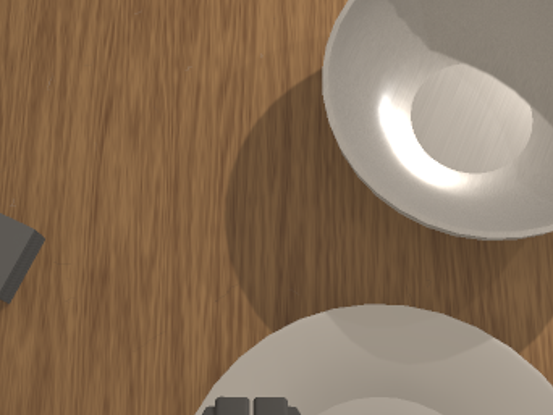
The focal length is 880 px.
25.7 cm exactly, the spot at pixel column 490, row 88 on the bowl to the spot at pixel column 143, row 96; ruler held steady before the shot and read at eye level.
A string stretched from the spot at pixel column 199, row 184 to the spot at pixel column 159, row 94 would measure 8 cm.
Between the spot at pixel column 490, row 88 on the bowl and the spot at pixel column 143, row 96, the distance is 25.7 cm.
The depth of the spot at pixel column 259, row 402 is 21.2 cm.
